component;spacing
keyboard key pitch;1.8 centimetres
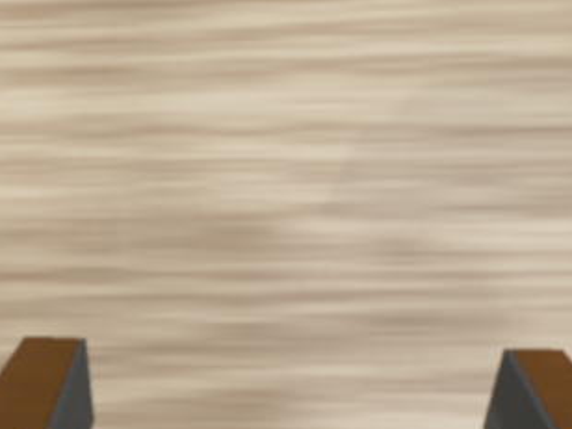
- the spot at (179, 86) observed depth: 16.3 centimetres
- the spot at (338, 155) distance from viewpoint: 16.2 centimetres
